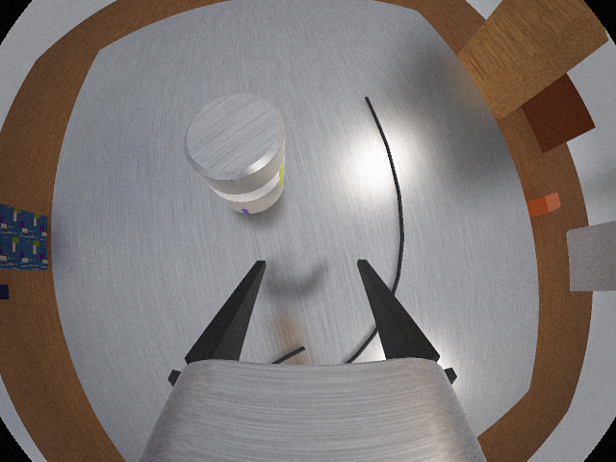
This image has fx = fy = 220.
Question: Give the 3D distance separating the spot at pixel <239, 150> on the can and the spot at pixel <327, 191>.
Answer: 136 millimeters

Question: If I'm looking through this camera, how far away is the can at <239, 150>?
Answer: 134 millimeters

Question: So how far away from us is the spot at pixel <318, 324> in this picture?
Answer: 230 millimeters

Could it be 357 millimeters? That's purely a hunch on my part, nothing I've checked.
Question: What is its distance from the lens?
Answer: 230 millimeters

